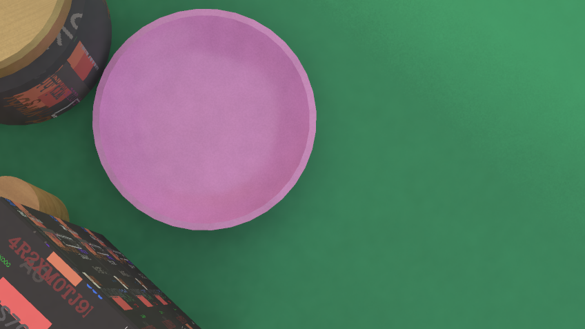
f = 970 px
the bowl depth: 447 mm.
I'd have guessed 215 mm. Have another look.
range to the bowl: 447 mm.
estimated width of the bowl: 99 mm.
